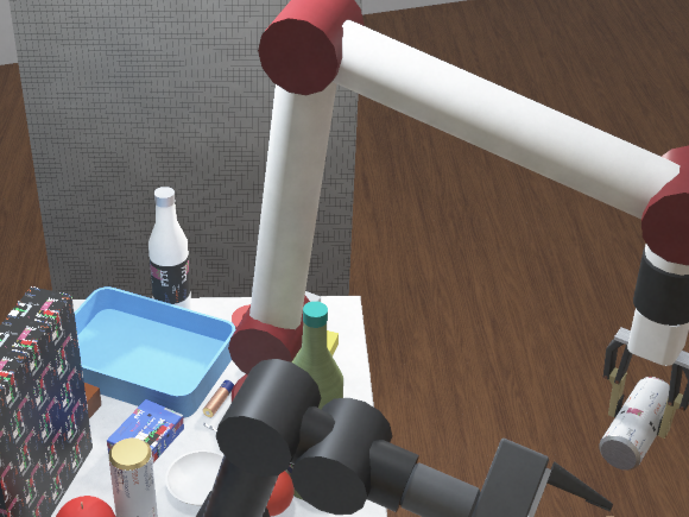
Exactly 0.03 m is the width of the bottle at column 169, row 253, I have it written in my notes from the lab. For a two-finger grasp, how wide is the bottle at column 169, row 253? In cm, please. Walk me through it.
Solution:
Physical span = 3.0 cm (your figure)
There's nothing to calculate: the width is 3.0 cm.
